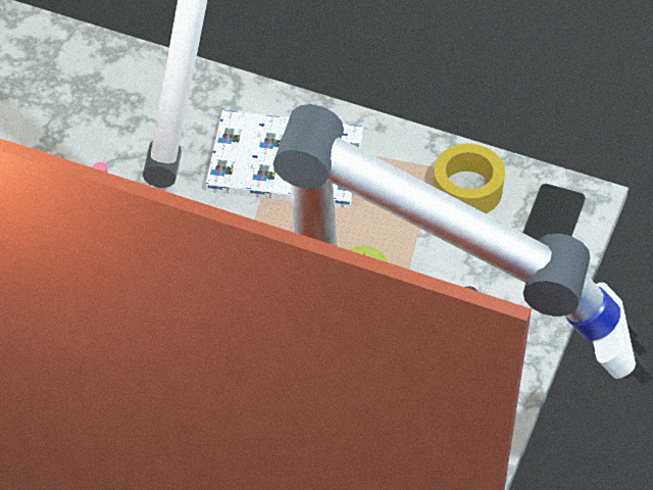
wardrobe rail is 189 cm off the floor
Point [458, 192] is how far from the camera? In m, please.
It's roughly 3.51 meters from the lens.
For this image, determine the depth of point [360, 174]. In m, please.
2.85 meters or so.
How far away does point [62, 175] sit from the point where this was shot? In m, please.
Roughly 2.9 meters from the viewpoint.
